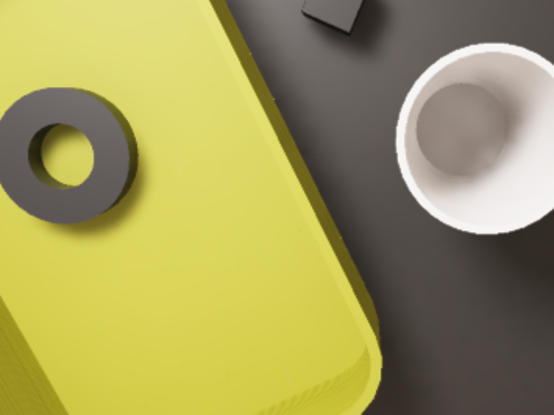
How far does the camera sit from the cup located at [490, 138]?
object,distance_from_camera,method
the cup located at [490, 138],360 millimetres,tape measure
360 millimetres
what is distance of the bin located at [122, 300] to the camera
~383 millimetres
